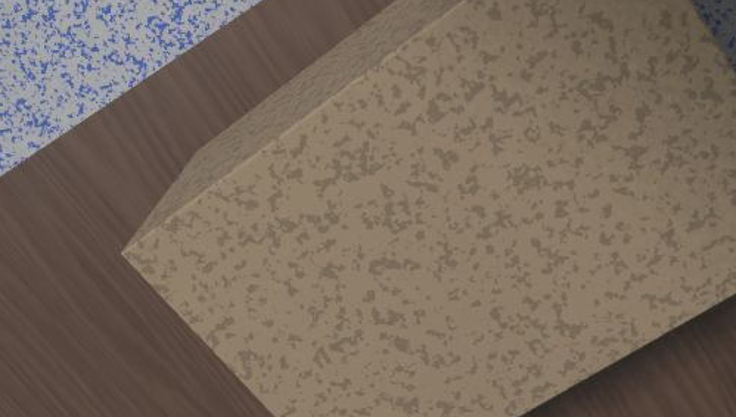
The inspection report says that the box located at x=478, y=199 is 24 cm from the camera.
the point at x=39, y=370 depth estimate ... 38 cm
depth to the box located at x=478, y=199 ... 24 cm
